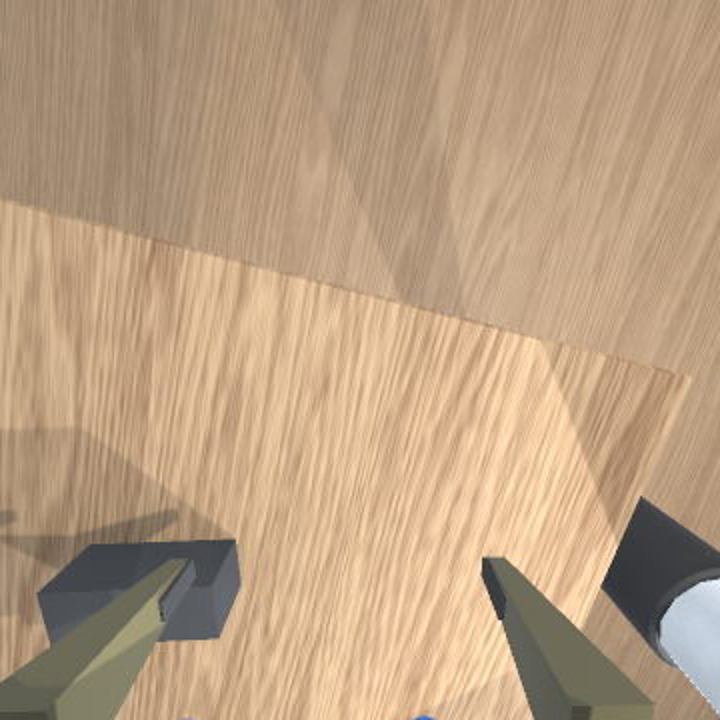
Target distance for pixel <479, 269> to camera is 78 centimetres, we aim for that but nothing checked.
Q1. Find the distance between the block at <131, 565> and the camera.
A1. 26.1 centimetres

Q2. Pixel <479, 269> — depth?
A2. 107.6 centimetres

